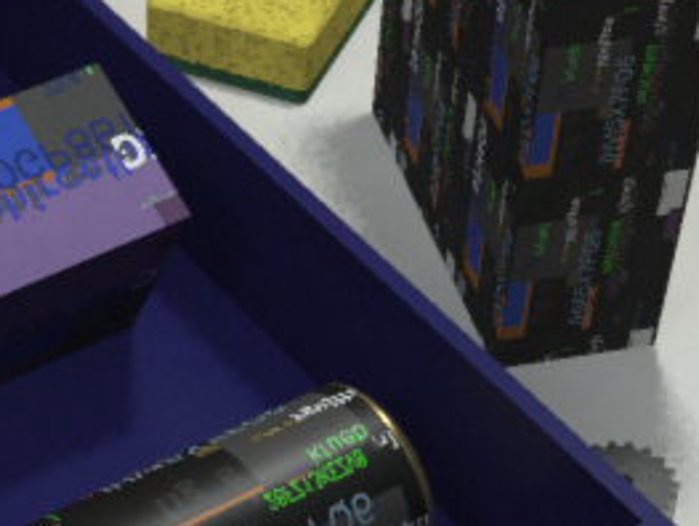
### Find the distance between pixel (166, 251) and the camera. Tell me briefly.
Somewhere near 745mm.

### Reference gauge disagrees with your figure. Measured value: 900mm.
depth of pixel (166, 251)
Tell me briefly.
Based on your figure, 900mm.

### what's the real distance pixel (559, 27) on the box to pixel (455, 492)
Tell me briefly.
187mm

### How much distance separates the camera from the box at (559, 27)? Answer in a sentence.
It's 847mm away.

